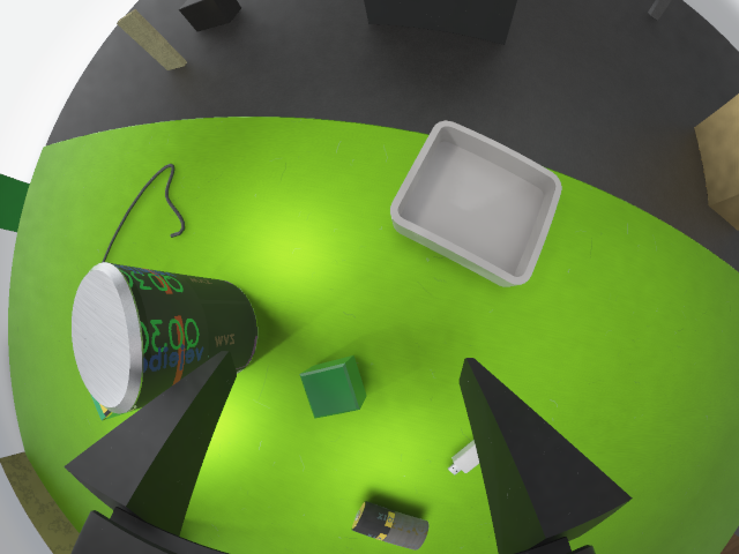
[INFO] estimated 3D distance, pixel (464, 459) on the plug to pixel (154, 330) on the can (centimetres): 19.3
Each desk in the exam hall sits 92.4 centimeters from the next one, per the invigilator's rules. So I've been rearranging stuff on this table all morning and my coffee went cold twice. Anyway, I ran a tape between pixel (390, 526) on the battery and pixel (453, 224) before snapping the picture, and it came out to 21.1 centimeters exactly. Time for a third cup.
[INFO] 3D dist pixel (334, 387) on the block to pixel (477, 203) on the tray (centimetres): 14.5
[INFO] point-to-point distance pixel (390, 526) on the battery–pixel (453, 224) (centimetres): 21.1
